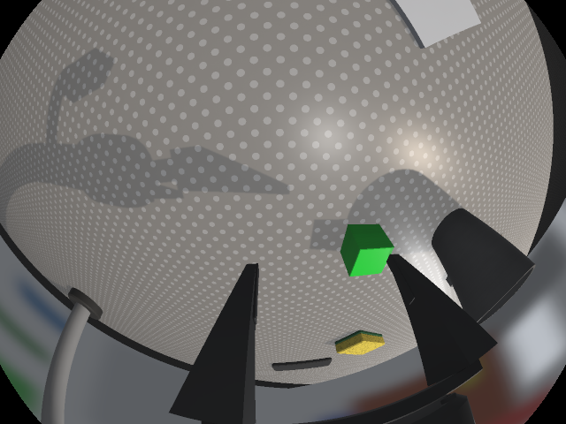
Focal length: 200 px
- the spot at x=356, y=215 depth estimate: 15 centimeters
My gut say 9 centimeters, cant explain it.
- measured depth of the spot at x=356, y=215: 15 centimeters
